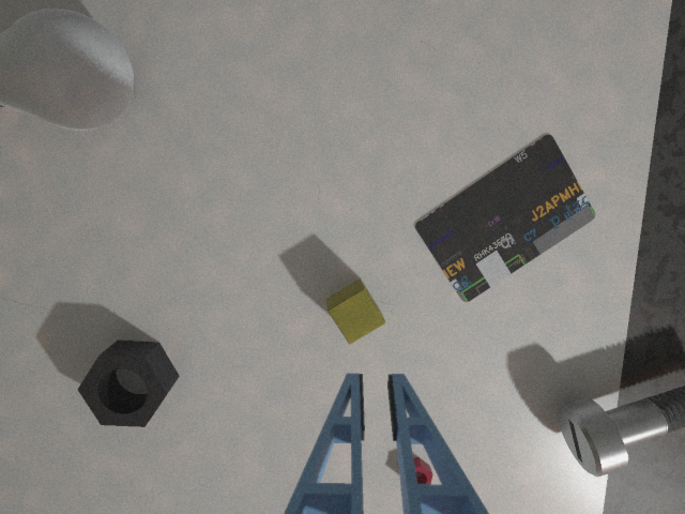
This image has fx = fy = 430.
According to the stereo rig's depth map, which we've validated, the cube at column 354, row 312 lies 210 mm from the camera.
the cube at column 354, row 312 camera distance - 210 mm
